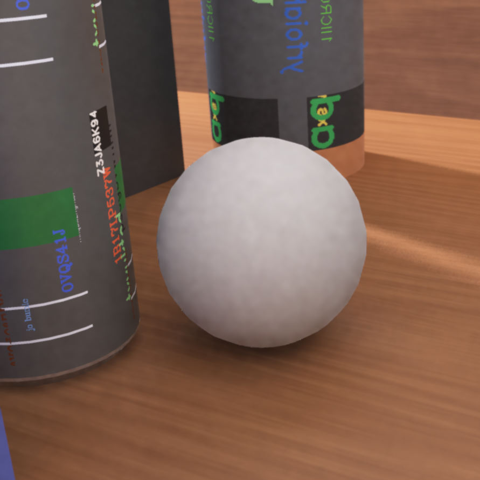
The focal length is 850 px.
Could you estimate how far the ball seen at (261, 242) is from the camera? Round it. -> approximately 0.2 m
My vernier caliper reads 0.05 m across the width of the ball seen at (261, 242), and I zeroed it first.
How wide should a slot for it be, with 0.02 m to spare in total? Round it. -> 0.07 m
